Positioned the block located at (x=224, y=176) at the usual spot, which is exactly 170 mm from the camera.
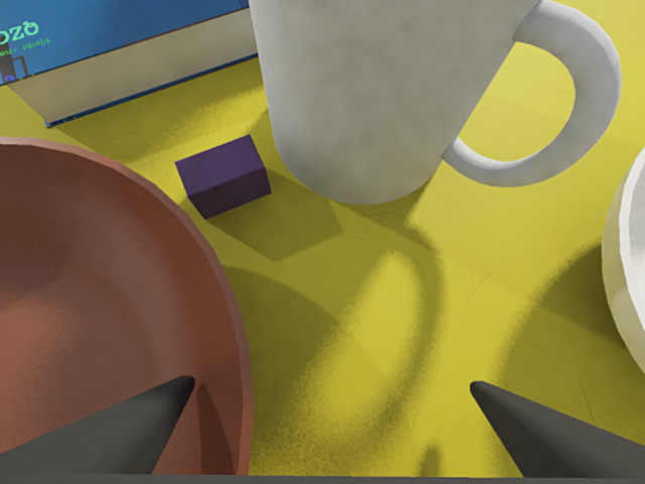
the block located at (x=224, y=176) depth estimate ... 170 mm
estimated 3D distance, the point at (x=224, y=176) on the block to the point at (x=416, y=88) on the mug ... 94 mm
